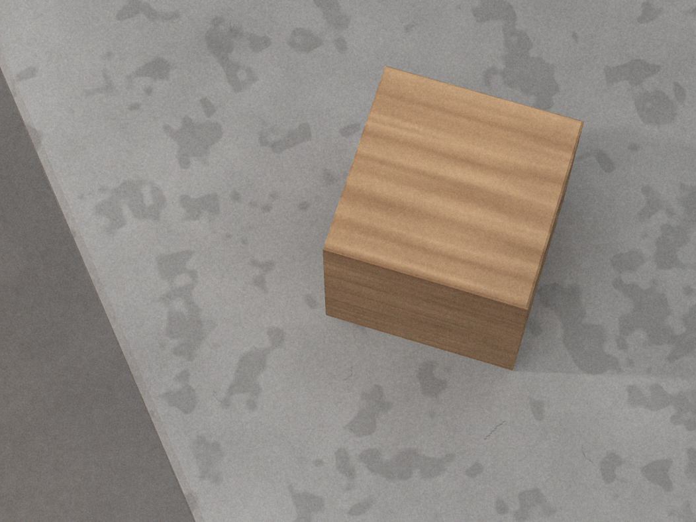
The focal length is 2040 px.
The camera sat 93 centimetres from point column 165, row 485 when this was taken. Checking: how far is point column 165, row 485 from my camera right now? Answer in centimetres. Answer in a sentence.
Measured from the camera, point column 165, row 485 is 93 centimetres away.

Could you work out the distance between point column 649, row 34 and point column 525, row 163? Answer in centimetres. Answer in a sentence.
A straight line from point column 649, row 34 to point column 525, row 163 would be 5.9 centimetres long.

